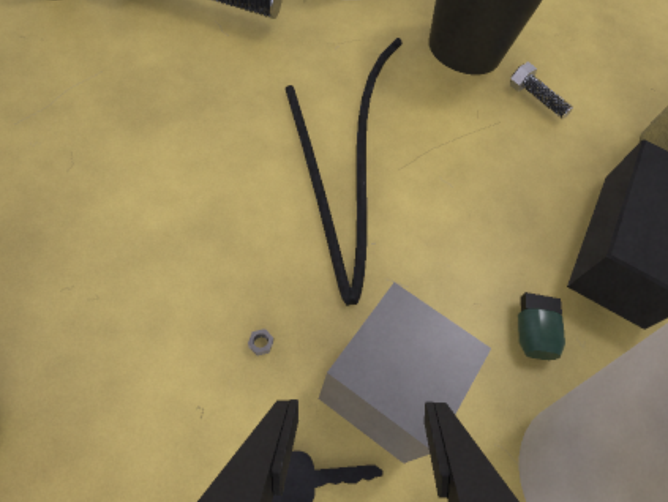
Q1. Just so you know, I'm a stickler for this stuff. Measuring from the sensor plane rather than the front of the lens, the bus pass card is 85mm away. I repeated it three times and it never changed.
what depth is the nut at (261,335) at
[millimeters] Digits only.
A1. 201

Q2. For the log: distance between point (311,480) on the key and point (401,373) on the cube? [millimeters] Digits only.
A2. 58

